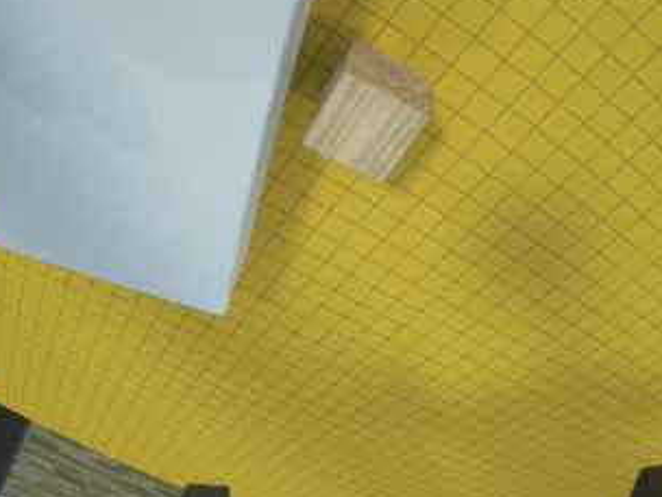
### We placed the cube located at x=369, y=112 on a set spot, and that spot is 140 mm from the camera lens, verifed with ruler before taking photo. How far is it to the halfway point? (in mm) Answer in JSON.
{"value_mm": 70}

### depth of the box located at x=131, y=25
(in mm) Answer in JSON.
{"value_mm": 118}

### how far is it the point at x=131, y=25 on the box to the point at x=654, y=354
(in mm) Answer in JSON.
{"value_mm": 237}

